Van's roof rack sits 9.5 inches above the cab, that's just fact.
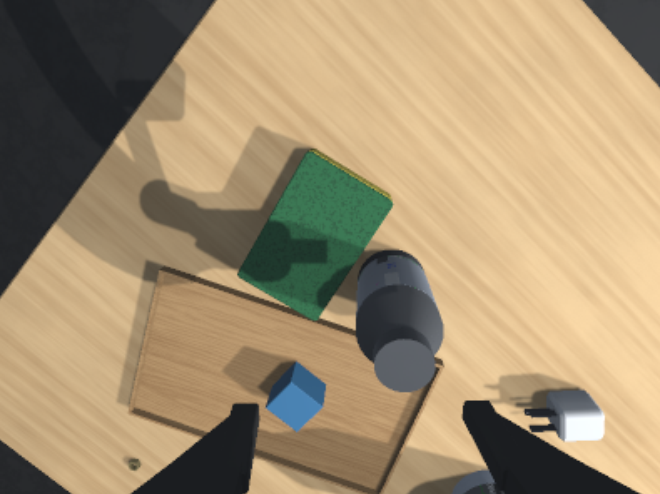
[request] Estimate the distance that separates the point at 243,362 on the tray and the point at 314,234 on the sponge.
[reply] Approx. 5.3 inches
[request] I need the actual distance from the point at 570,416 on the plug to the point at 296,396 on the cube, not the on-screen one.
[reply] Approx. 7.6 inches
